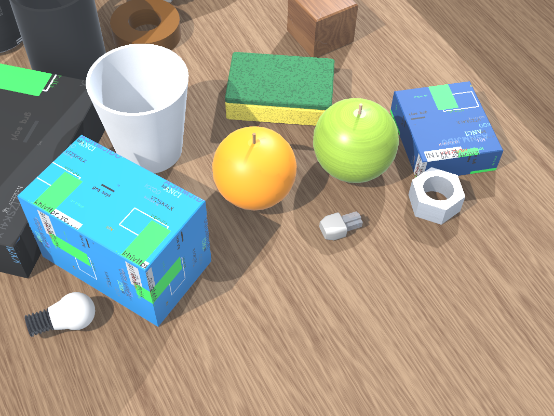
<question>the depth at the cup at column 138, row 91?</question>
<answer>Approx. 65.7 cm</answer>
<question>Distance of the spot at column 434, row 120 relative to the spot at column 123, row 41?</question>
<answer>Approx. 30 cm</answer>
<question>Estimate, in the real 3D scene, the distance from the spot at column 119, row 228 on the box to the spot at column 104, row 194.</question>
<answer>Approx. 3.1 cm</answer>
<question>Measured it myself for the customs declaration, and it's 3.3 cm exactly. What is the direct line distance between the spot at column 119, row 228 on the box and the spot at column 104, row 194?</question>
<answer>3.3 cm</answer>
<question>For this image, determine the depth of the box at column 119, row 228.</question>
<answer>Approx. 55.3 cm</answer>
